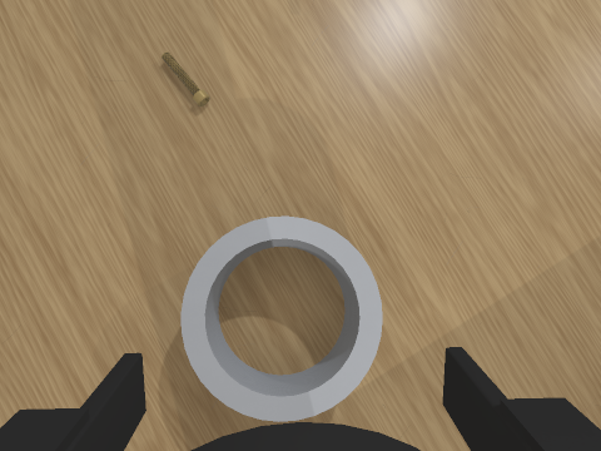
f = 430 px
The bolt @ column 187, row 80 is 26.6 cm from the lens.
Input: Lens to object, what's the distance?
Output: From what you told me, 26.6 cm.
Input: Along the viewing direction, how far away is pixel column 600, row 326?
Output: The depth is 26.6 cm.
